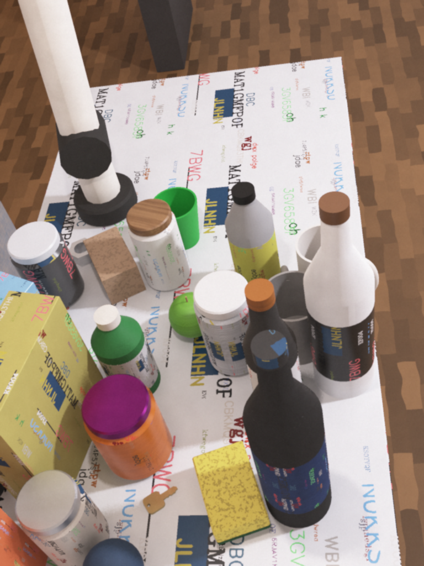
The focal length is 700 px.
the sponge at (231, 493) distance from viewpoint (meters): 0.78
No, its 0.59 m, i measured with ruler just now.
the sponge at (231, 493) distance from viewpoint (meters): 0.59
